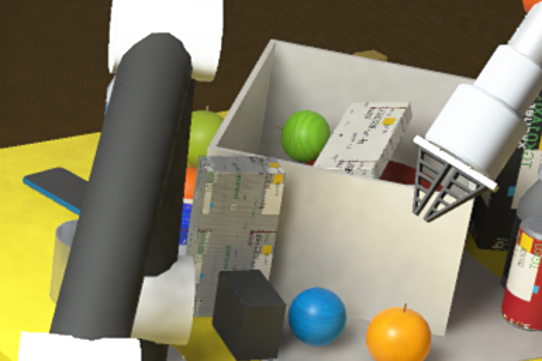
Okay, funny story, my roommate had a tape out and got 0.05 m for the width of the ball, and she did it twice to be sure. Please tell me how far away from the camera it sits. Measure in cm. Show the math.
Physical size = 5.0 cm, as given
Edges: (289, 316), (345, 316)
Size in the image = 345 − 289 = 56 px
Focal length ≈ 1740 px
Depth = focal length × physical size / size in the image = 1740 × 5.0 / 56 = 155.4 cm
